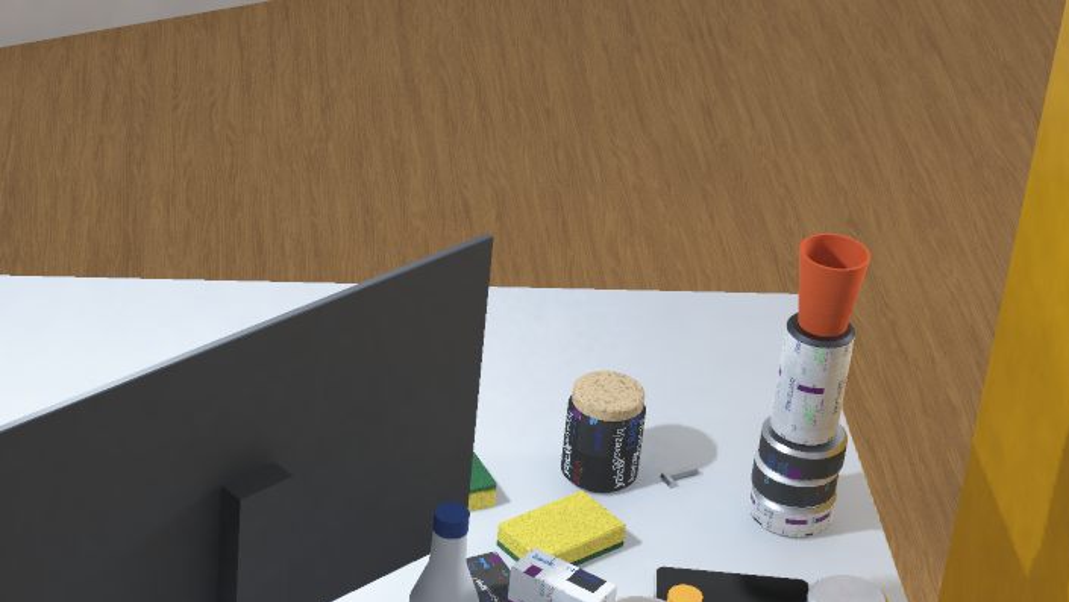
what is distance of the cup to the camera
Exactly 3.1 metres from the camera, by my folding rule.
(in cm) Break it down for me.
Distance from the camera = 310.0 cm (given)
No estimate is needed, so the answer is 310.0 cm.
